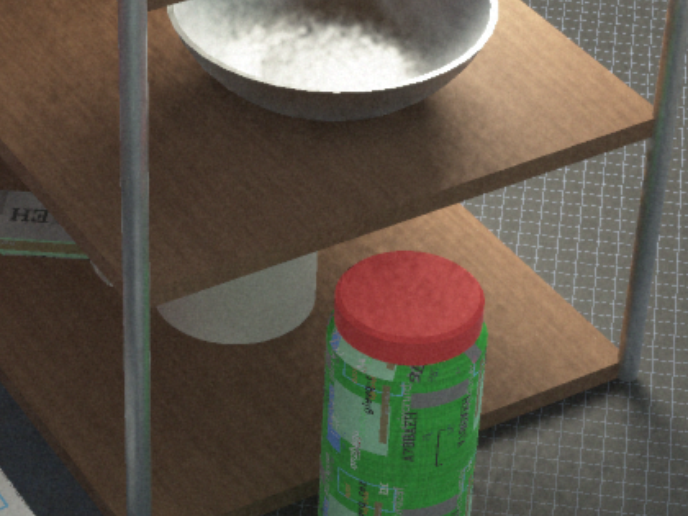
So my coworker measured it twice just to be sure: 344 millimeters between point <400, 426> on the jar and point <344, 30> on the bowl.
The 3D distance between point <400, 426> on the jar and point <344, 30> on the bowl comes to 344 millimeters.
